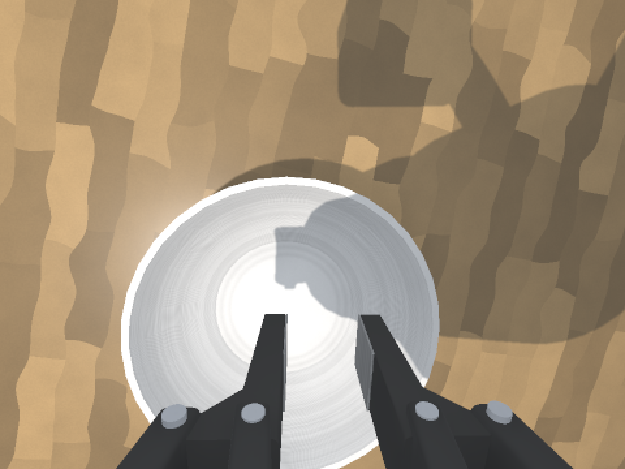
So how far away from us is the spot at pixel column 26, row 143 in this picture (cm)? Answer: Relative to the camera, the spot at pixel column 26, row 143 sits at a depth of 15.9 centimetres.
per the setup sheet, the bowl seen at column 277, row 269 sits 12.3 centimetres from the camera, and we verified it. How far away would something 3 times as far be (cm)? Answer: It works out to 36.9 centimetres.
